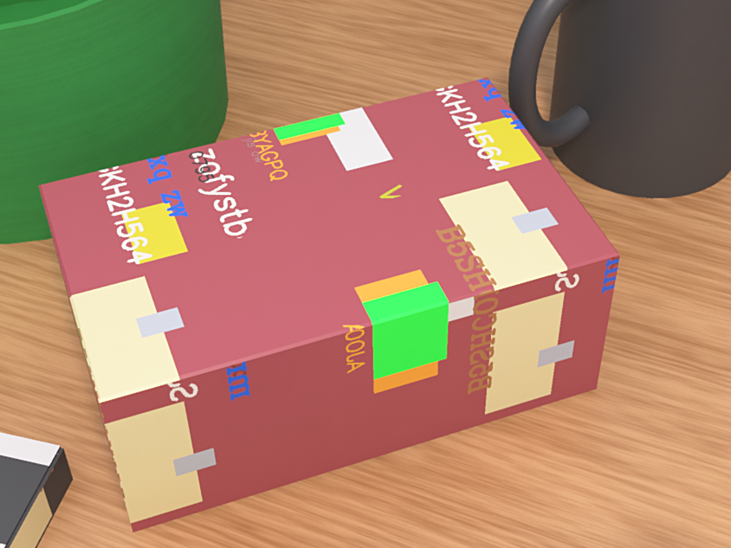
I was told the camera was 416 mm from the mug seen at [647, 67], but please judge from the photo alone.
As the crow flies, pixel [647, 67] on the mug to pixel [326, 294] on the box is 158 mm.
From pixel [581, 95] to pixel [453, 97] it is 67 mm.
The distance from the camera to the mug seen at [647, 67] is 442 mm.
